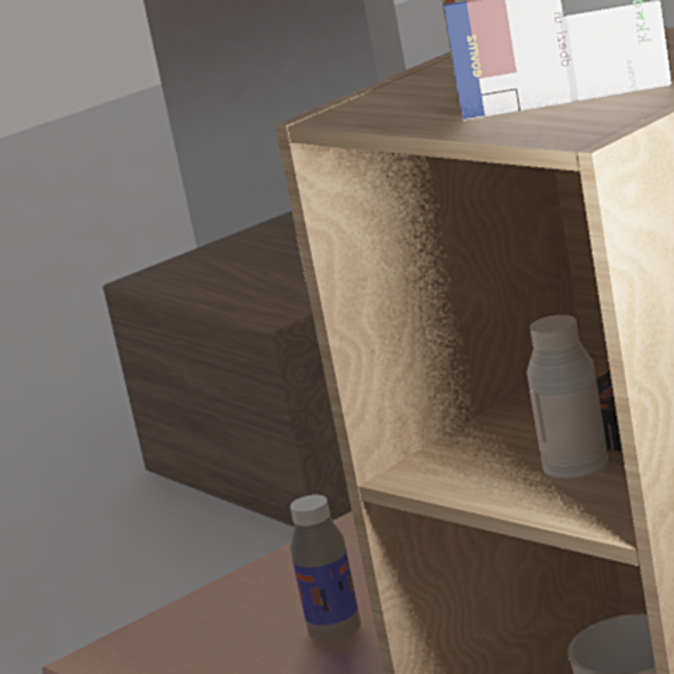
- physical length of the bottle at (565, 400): 0.11 meters
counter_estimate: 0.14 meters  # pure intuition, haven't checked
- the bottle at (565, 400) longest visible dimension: 0.11 meters
